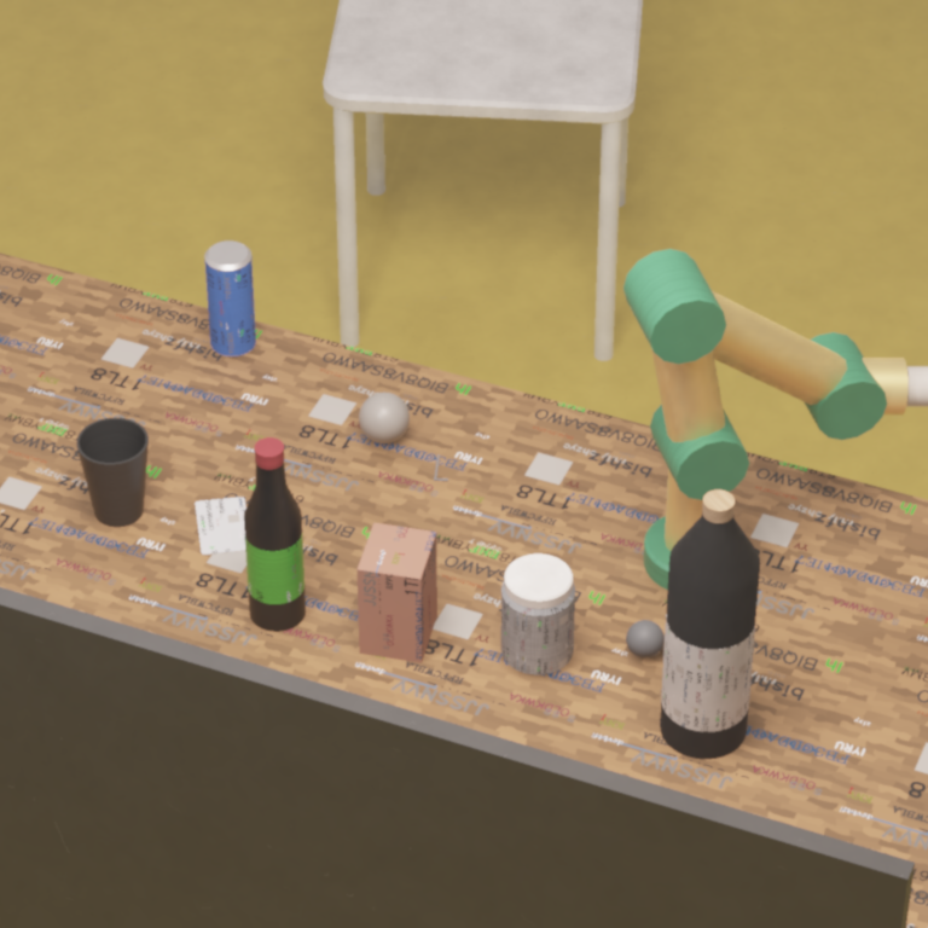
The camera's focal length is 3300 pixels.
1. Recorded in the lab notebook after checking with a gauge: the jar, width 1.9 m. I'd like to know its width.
That 1.9 m doesn't fit this picture. I'd estimate 0.07 m.
